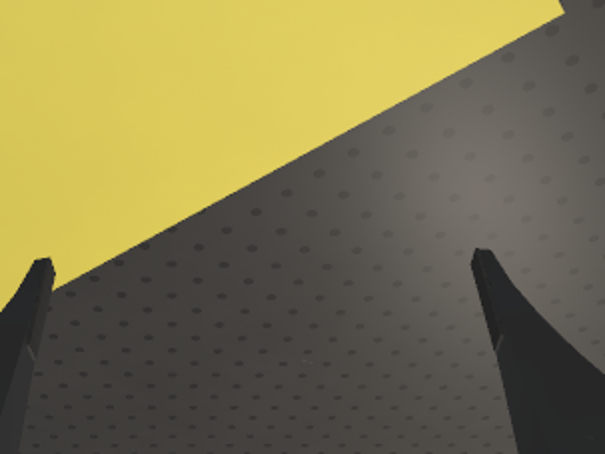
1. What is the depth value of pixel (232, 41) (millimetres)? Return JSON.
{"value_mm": 235}
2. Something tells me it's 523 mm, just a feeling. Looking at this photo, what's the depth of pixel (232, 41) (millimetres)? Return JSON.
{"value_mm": 235}
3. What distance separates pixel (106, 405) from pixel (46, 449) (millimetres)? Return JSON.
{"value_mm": 65}
